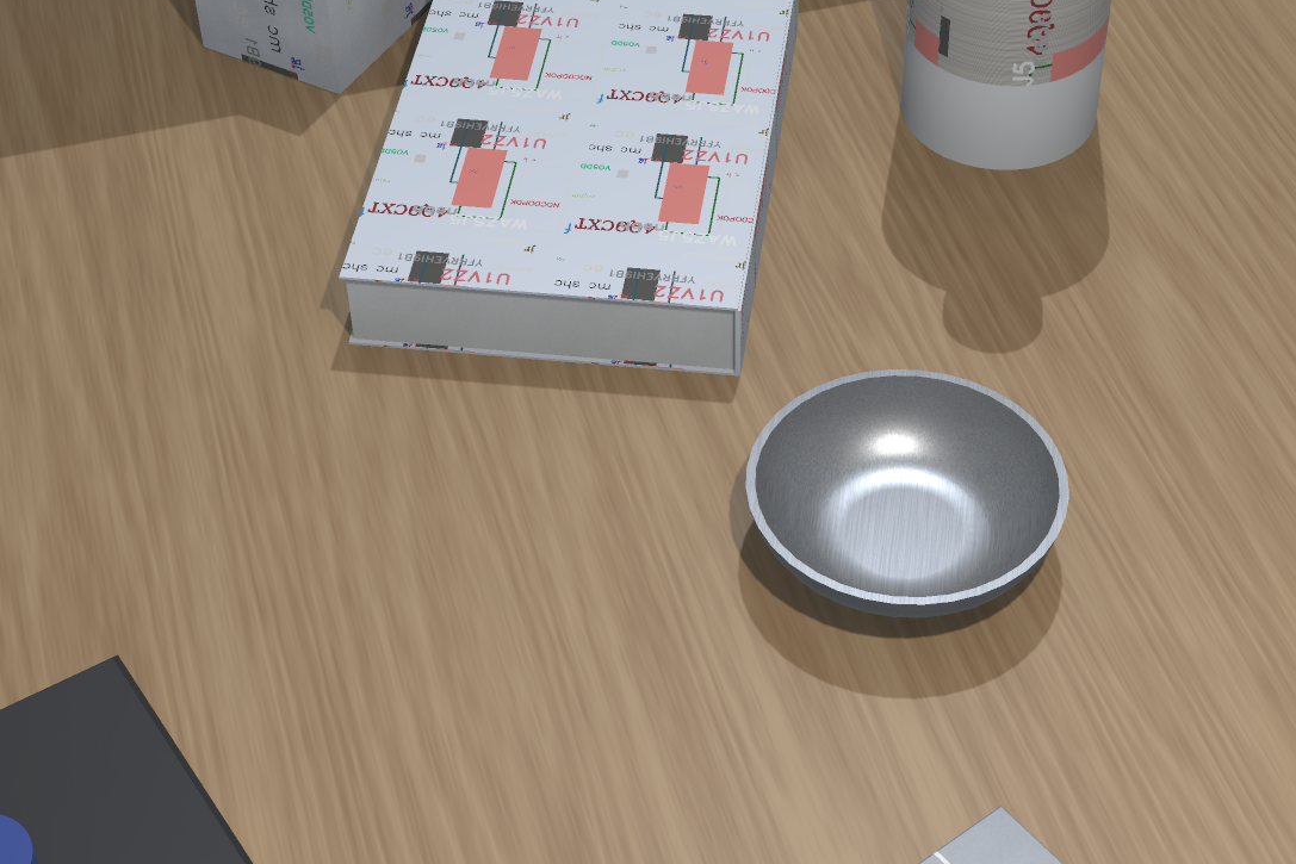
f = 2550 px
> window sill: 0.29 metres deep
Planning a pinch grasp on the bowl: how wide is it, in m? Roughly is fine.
0.1
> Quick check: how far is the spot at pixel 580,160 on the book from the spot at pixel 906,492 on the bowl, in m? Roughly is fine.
0.18
